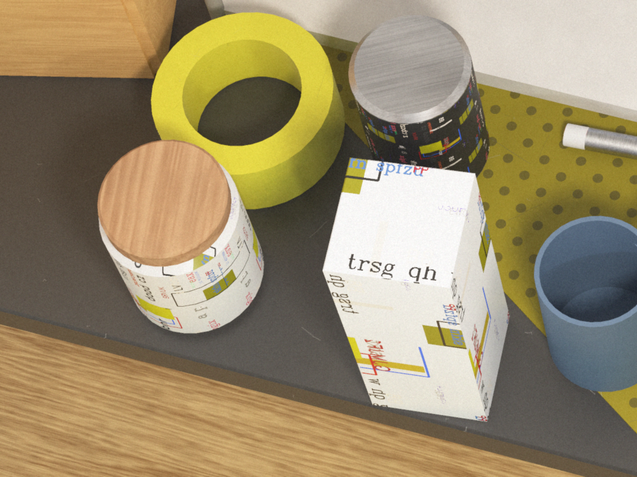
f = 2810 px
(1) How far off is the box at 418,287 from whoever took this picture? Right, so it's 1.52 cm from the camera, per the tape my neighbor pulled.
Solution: It looks closer to 1.52 metres, so I'd double-check that 1.52 cm.
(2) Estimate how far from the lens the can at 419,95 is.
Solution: 1.66 metres.
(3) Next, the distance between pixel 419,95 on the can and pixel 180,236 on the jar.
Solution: 0.16 metres.
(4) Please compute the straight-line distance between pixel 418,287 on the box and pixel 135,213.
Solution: 0.22 metres.
